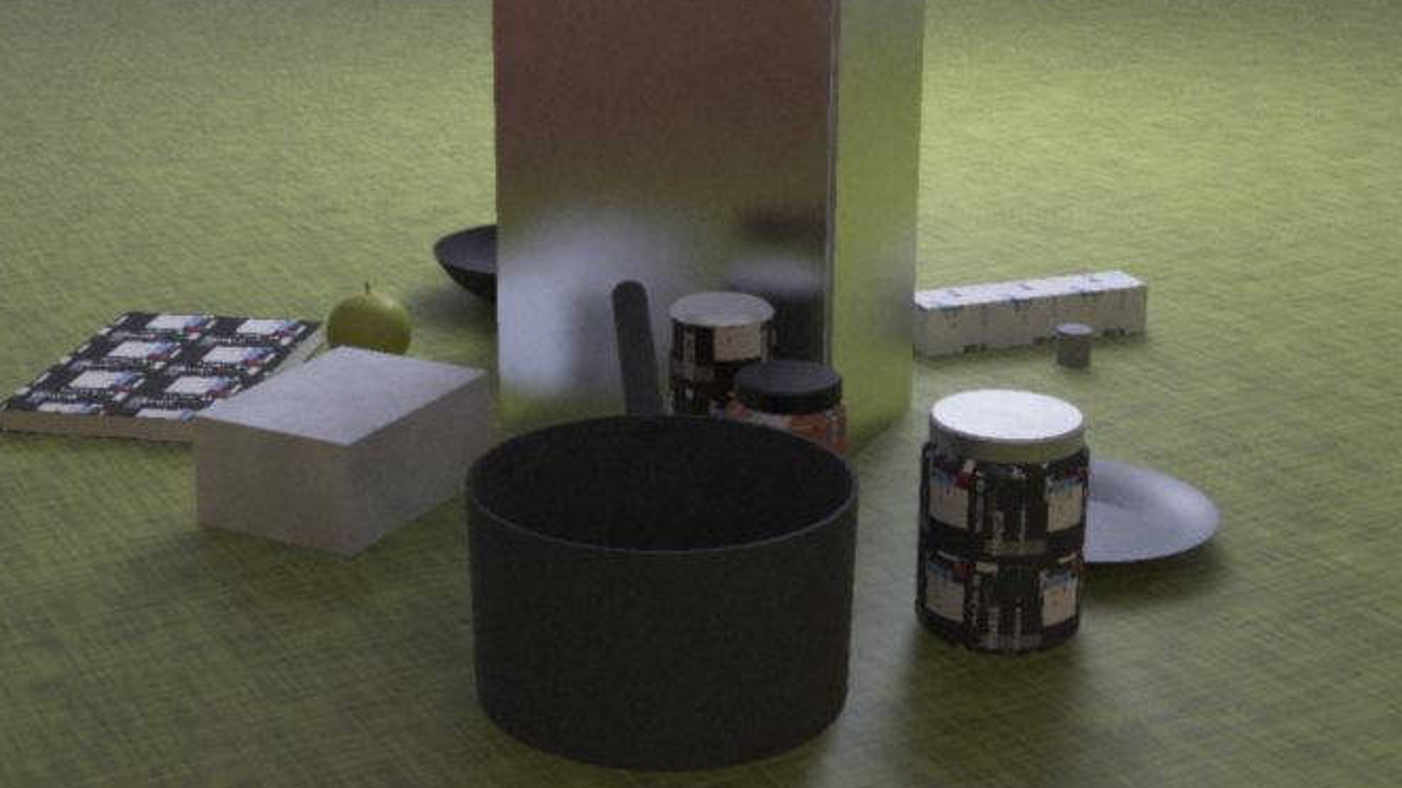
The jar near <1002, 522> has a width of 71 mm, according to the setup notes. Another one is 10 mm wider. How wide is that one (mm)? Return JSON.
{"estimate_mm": 81}
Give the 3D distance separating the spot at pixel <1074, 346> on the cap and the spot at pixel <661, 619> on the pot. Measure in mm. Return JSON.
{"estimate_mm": 584}
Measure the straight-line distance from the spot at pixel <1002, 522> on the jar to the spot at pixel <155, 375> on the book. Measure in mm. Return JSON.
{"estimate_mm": 570}
